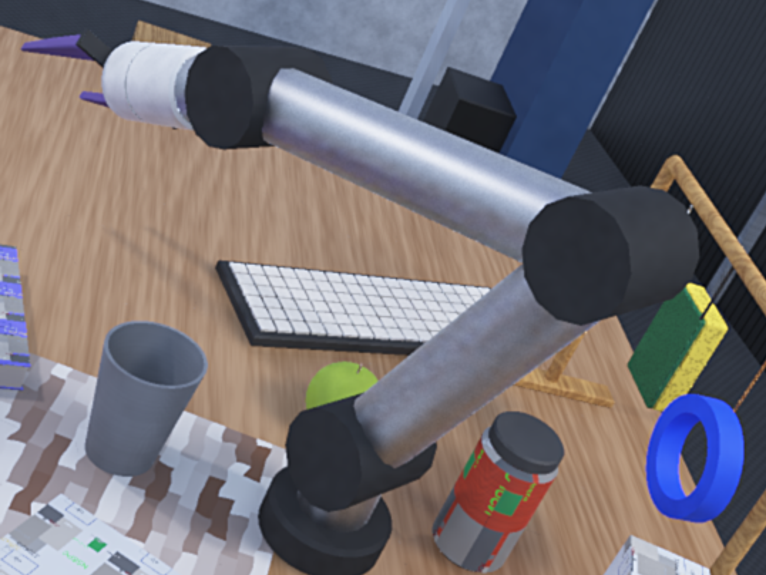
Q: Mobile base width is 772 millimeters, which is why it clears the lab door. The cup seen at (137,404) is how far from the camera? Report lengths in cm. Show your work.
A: Physical size ≈ 12.4 cm
Edges: (99, 466), (169, 326)
Size in the image = √((169 − 99)² + (466 − 326)²) = 157 px
Focal length ≈ 1220 px
Distance = focal length × physical size / size in the image = 1220 × 12.4 / 157 = 96.4 cm
